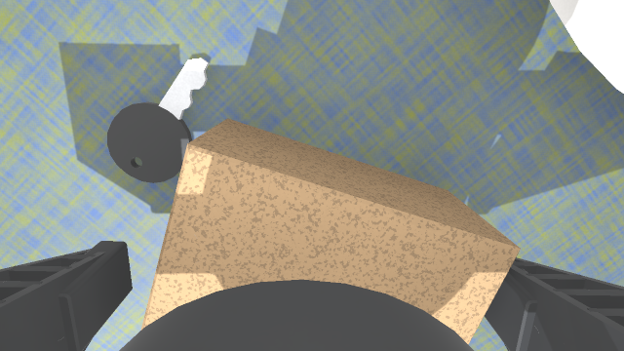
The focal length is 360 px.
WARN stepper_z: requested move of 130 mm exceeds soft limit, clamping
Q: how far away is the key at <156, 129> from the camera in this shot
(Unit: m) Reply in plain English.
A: The key at <156, 129> is at a depth of 0.124 m.
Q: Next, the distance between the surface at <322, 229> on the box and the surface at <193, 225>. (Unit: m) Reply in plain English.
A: The direct distance between the surface at <322, 229> on the box and the surface at <193, 225> works out to 0.031 m.
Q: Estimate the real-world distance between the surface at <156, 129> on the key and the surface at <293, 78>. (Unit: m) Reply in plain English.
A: The vector from the surface at <156, 129> on the key to the surface at <293, 78> has a length of 0.051 m.
